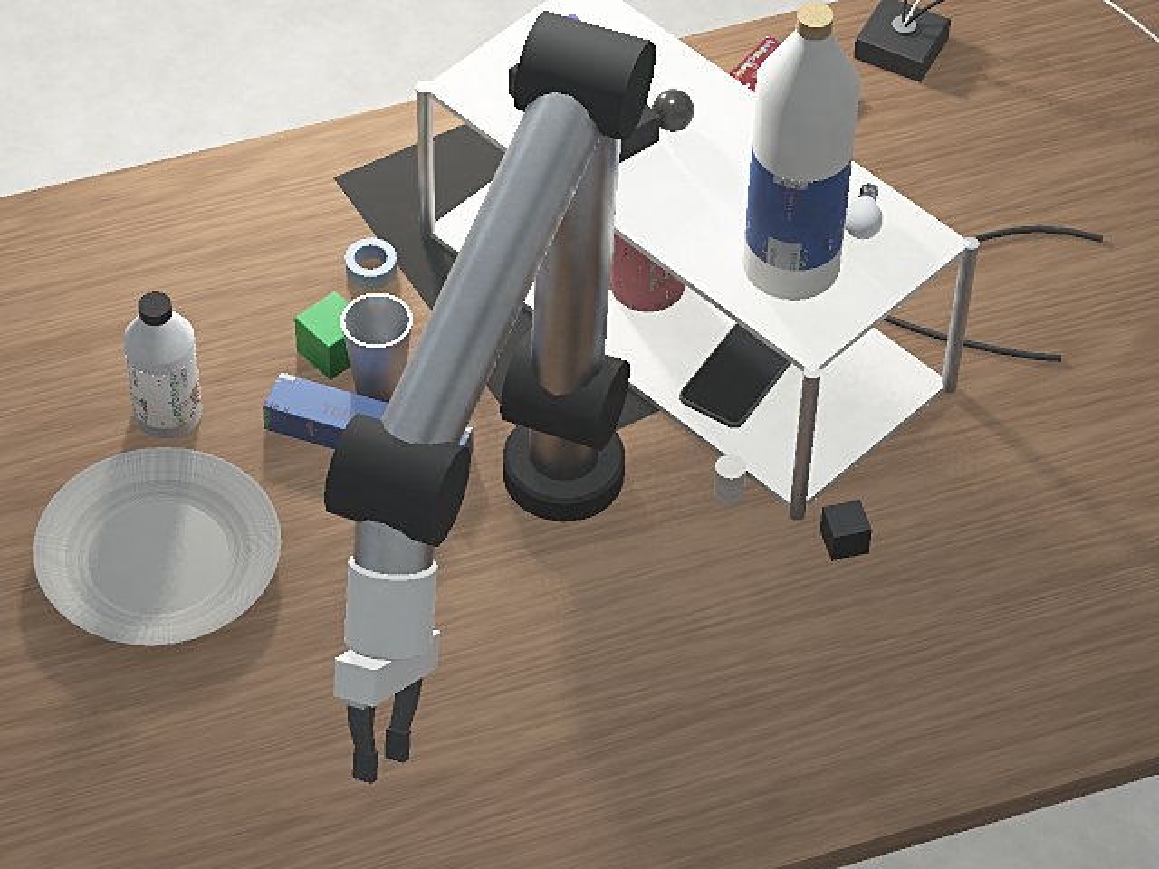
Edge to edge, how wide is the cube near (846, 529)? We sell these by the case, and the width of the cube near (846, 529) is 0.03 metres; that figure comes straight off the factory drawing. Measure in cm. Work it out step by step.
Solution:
True span = 3.0 cm, as given
Answer: 3.0 cm
